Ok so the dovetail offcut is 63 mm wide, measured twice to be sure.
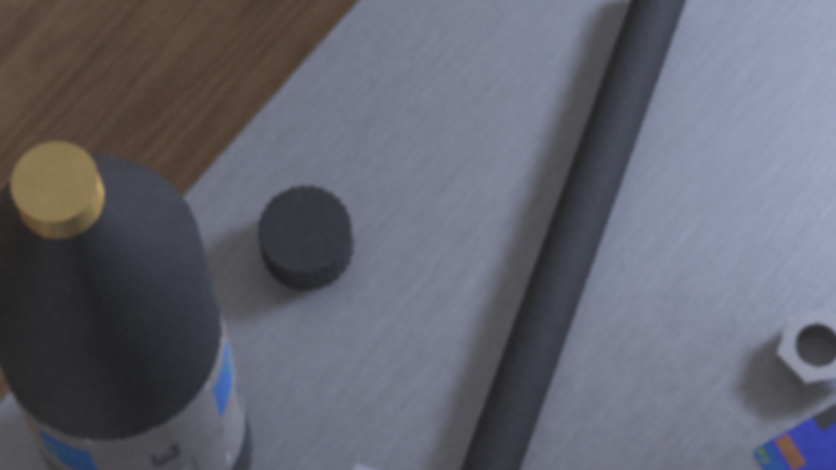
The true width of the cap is 41 mm.
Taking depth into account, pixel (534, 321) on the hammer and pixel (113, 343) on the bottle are 281 mm apart.
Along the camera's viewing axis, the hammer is 1292 mm out.
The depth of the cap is 1309 mm.
